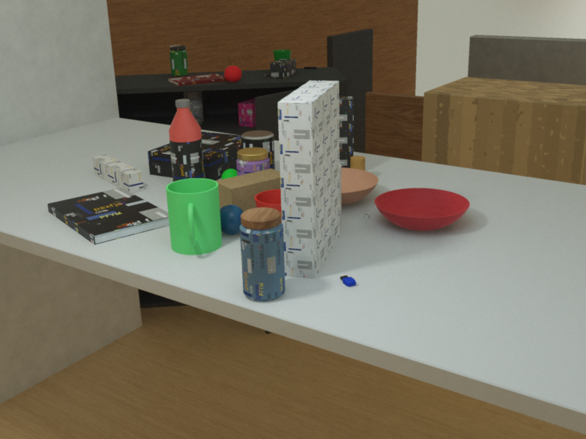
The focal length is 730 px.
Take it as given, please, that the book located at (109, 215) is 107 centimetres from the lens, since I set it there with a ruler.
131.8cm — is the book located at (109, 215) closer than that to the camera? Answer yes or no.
yes
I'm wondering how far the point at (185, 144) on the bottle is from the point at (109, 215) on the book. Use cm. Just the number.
17.3
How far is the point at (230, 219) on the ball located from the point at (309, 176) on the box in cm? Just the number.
19.9
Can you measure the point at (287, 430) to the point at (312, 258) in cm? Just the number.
78.9
